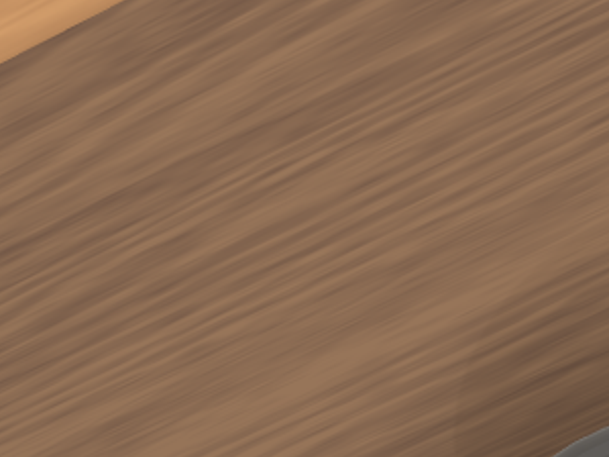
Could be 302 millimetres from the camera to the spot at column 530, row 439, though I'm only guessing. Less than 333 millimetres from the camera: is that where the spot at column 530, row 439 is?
Yes.

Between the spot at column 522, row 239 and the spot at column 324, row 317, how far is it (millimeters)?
52 millimetres.

